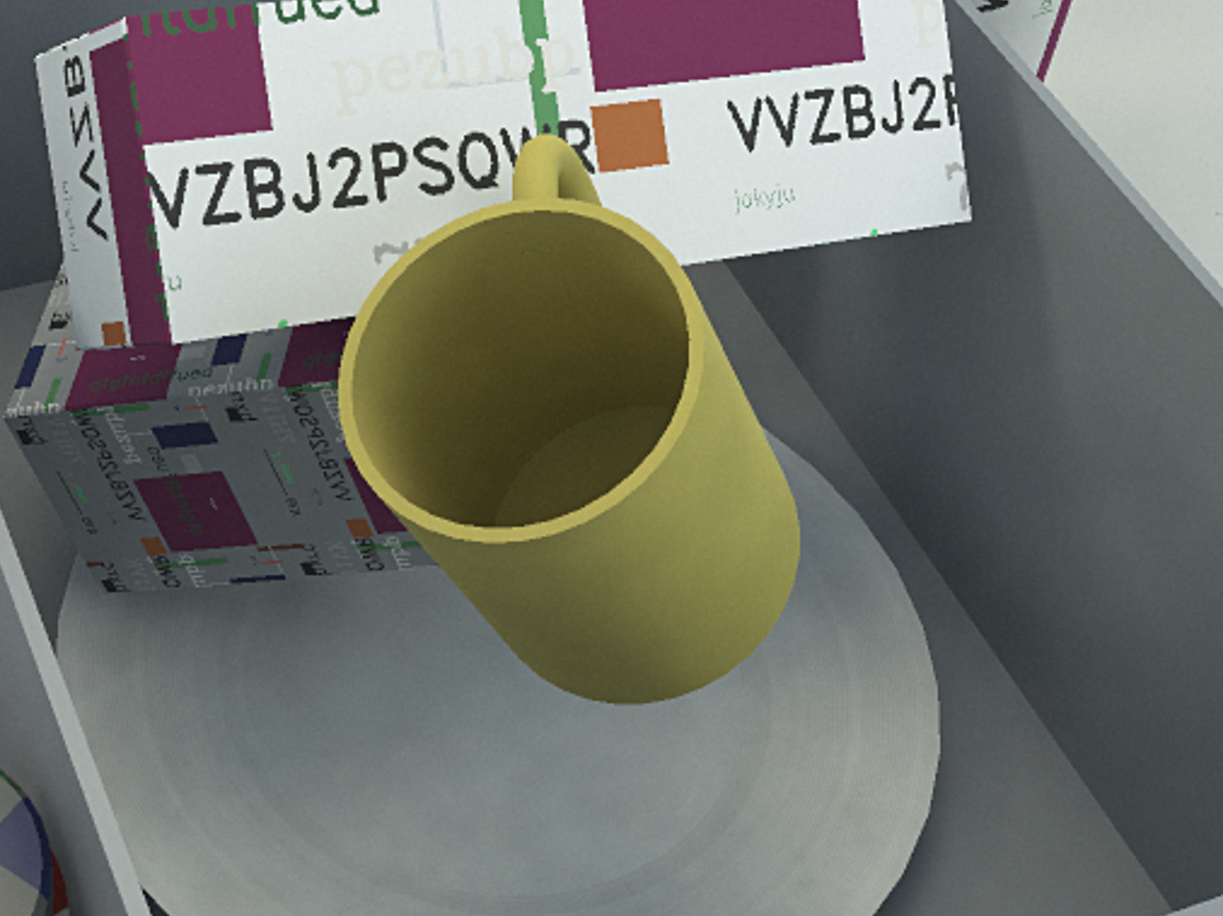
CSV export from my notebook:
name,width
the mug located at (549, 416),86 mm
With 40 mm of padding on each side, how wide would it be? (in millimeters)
166 mm
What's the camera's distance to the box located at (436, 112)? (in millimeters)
664 mm
